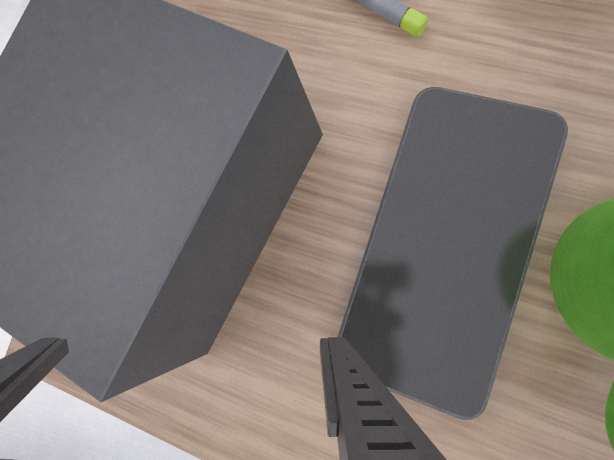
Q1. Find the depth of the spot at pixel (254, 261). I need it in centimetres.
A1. 20.5

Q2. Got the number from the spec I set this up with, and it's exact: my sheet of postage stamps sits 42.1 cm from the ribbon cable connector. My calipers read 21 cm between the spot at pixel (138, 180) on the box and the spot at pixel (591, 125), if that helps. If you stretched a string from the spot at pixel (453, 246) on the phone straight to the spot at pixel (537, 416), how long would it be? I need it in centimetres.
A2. 8.8

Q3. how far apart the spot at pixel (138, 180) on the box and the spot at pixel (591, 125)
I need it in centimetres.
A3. 21

